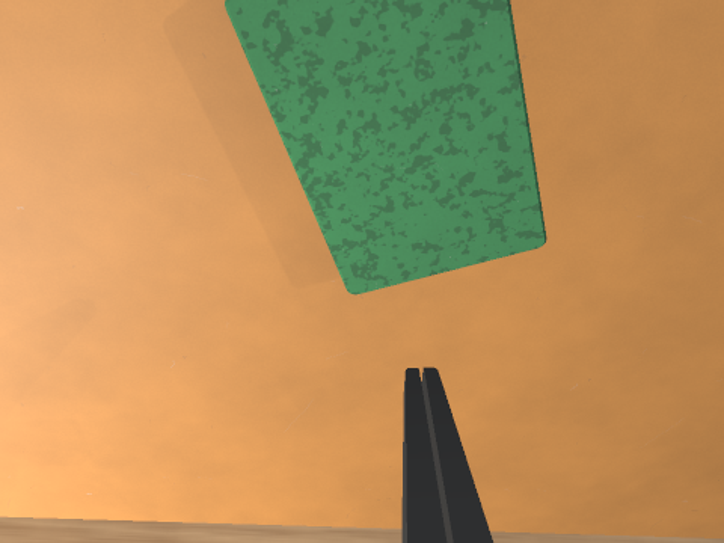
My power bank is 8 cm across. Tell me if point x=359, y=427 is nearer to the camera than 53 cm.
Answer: yes
